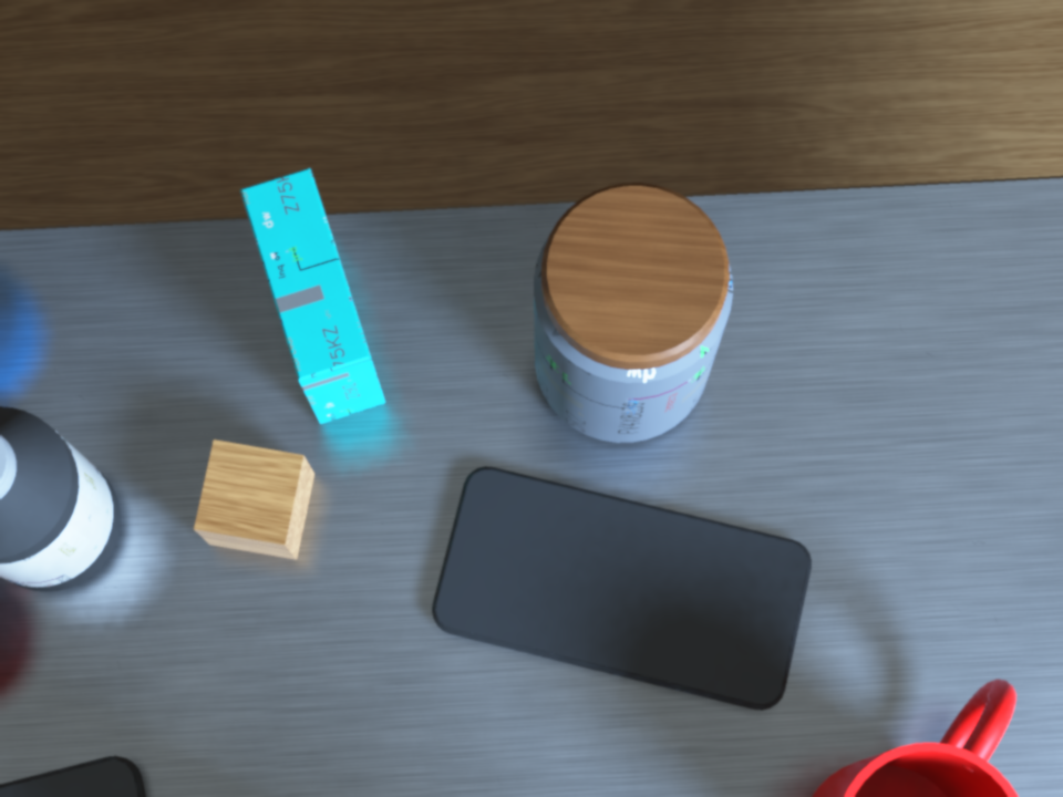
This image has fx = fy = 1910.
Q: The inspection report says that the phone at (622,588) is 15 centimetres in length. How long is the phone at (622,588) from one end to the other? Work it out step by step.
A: True size = 15.0 cm (as stated)
There's nothing to calculate: the length is 15.0 cm.
